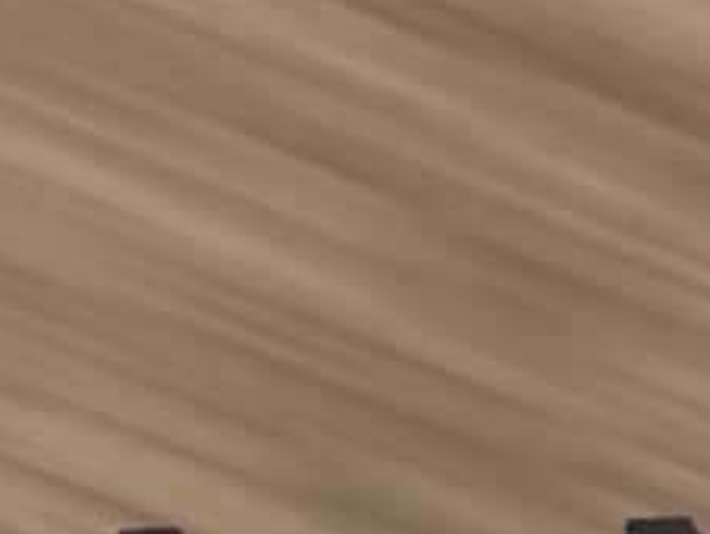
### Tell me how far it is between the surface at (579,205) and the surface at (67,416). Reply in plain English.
The distance from the surface at (579,205) to the surface at (67,416) is 2.9 inches.

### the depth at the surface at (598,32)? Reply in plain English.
The distance from the camera to the surface at (598,32) is 5.9 inches.

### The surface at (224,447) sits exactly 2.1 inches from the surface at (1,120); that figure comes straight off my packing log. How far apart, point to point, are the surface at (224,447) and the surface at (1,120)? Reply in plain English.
Measured in 3D, the distance from the surface at (224,447) to the surface at (1,120) is 2.1 inches.

